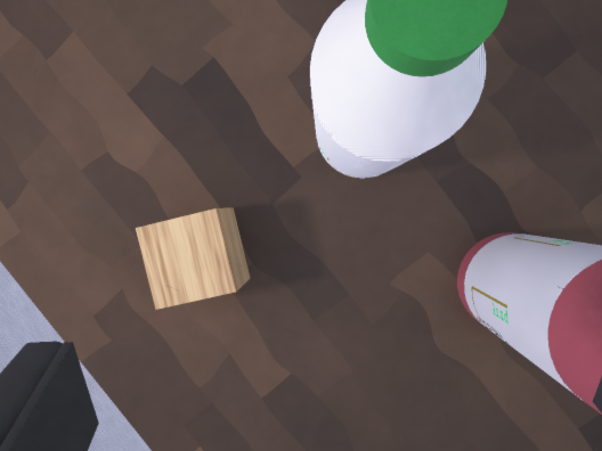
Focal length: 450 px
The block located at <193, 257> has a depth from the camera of 25.4 centimeters.
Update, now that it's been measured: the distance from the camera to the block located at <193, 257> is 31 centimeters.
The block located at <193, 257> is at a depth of 31 centimeters.
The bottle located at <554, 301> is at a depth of 21.6 centimeters.
